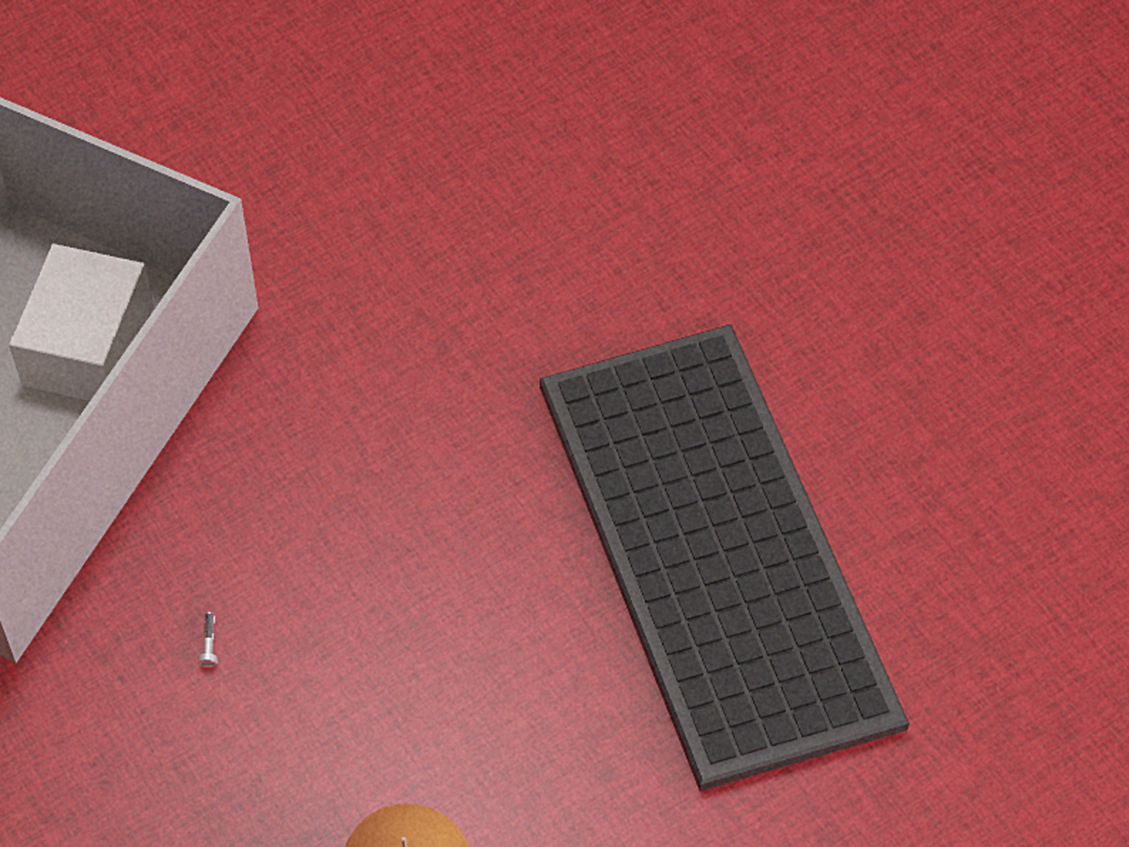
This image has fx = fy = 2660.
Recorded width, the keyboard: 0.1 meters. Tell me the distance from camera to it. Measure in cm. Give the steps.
True span ~ 10.0 cm (your figure)
Opposite edges: (622, 594), (816, 517)
Span in the image = sqrt((816 - 622)**2 + (594 - 517)**2) = 209 px
Distance = focal length * true span / span in the image = 2660 * 10.0 / 209 = 127.3 cm
